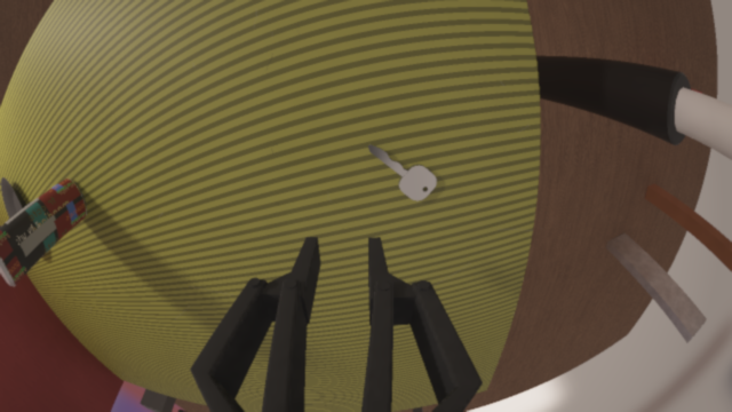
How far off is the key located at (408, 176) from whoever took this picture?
Approximately 17.3 cm.

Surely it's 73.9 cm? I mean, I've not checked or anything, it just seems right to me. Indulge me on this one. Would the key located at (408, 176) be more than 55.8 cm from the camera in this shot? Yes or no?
no

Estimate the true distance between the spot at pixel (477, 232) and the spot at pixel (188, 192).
About 23.8 cm, straight-line.

